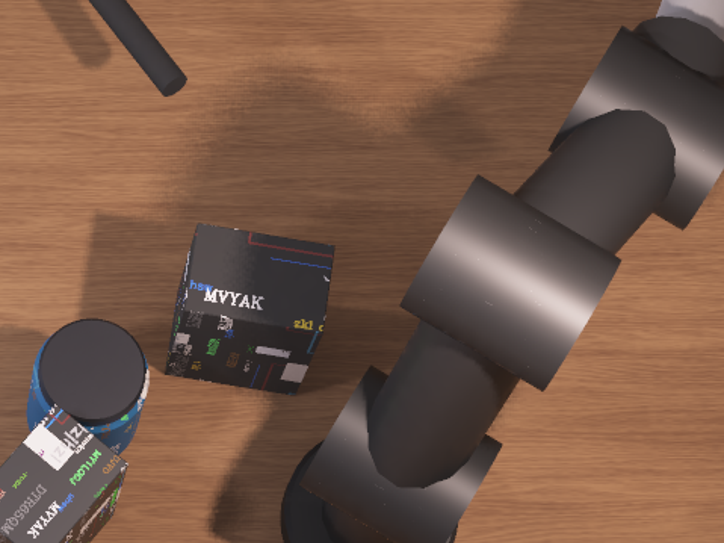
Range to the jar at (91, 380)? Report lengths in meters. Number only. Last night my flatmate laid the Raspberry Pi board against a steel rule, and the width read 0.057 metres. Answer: 2.4
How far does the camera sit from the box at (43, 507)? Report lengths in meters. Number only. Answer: 2.34
